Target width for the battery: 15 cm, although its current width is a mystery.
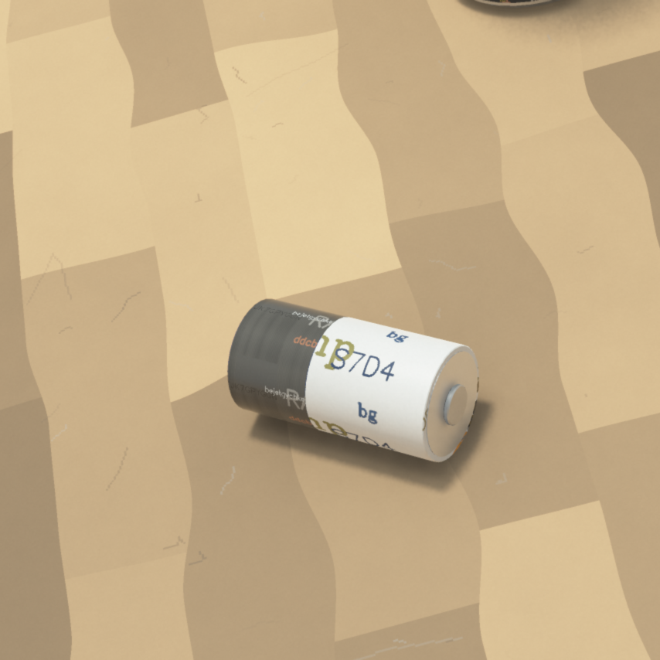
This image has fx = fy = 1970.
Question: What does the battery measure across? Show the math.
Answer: Distance from the camera ≈ 42.9 cm
Endpoints: (338, 434), (366, 321)
Apparent size = √((366 − 338)² + (434 − 321)²) = 116 px
Real size = distance from the camera × apparent size ÷ focal length = 42.9 × 116 ÷ 1970 = 2.5 cm
